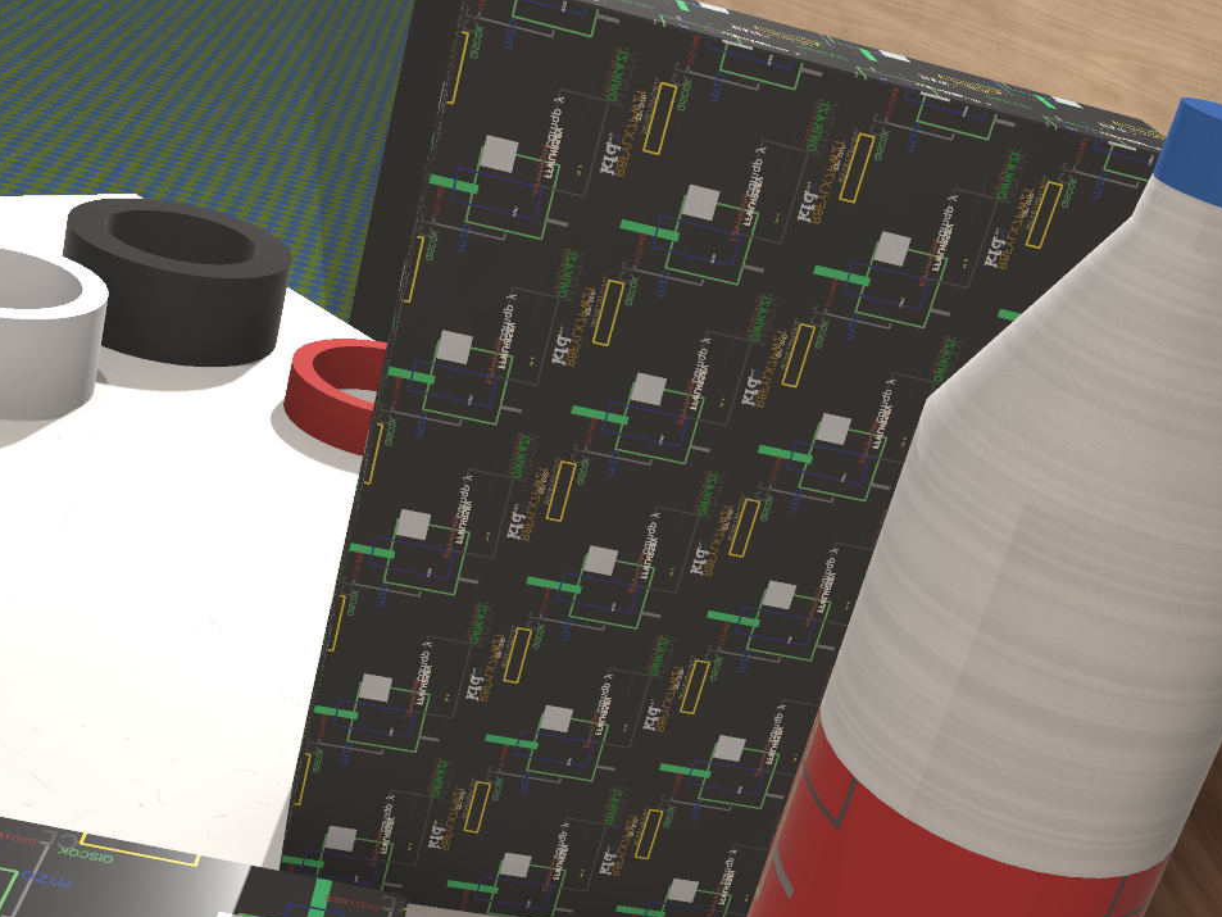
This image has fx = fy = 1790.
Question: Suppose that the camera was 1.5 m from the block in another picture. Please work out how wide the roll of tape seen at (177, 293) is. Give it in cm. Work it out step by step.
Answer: Distance from the camera ≈ 89.7 cm
Endpoints: (87, 269), (283, 301)
Apparent size = √((283 − 87)² + (301 − 269)²) = 199 px
Real size = distance from the camera × apparent size / focal length = 89.7 × 199 / 1790 = 10.0 cm
